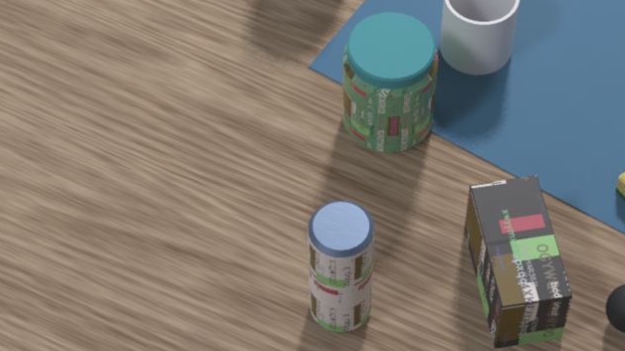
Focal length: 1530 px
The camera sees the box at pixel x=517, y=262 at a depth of 1.27 m.
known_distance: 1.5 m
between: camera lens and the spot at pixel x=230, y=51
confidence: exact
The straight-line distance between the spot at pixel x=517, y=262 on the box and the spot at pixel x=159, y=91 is 0.4 m.
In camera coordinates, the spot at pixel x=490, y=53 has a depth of 1.45 m.
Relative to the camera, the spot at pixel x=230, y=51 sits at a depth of 1.5 m.
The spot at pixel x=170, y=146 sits 1.44 m from the camera.
